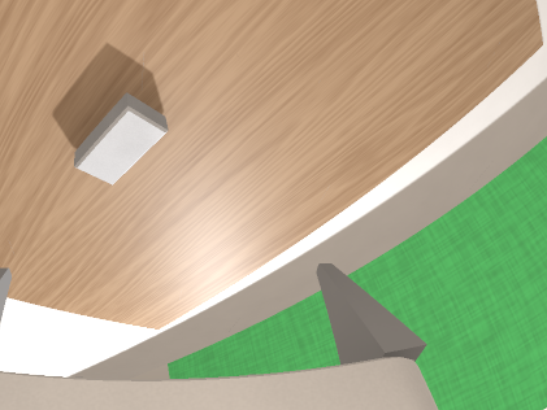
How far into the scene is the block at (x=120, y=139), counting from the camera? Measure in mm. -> 174 millimeters
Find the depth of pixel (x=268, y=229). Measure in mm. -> 306 millimeters
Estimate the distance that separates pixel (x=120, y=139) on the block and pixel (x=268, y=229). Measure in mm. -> 159 millimeters
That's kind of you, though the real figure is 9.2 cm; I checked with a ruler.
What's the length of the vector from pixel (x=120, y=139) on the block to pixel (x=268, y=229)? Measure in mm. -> 92 millimeters
